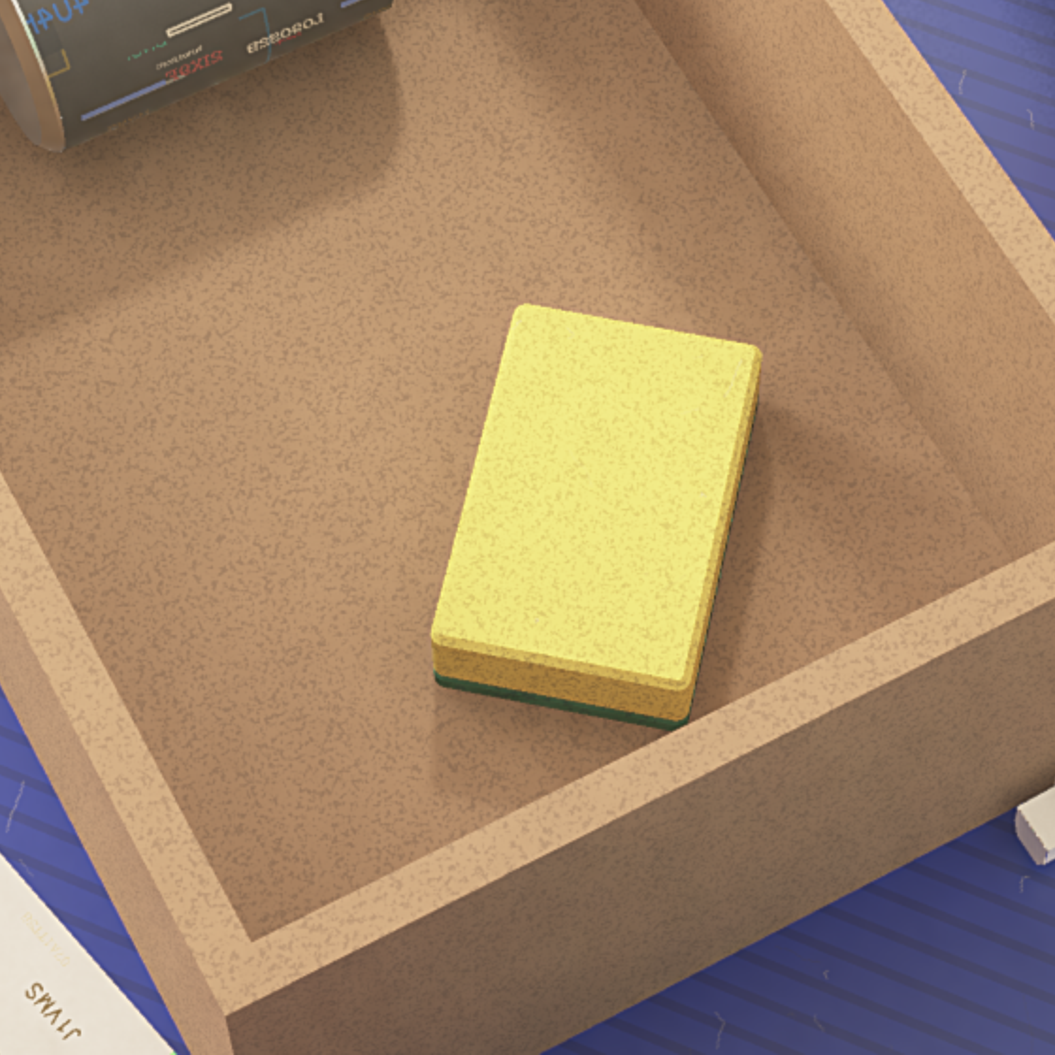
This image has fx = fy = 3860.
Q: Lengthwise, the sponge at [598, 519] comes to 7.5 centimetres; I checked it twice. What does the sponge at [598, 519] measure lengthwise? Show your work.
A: True size = 7.5 cm (as stated)
So the length is 7.5 cm.
